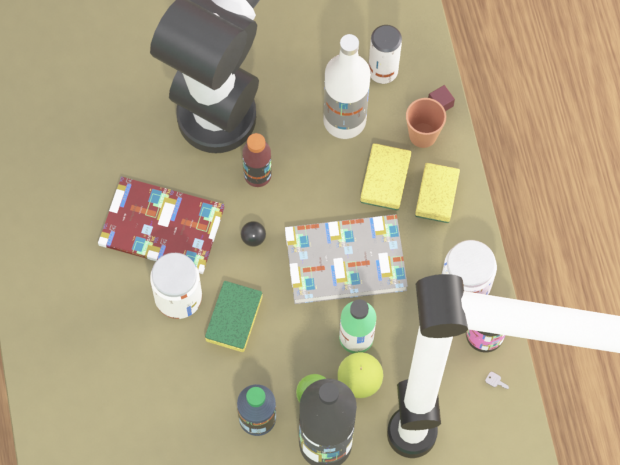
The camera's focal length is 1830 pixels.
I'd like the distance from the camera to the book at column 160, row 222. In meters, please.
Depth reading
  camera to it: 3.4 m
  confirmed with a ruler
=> 3.4 m
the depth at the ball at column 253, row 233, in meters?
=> About 3.4 m
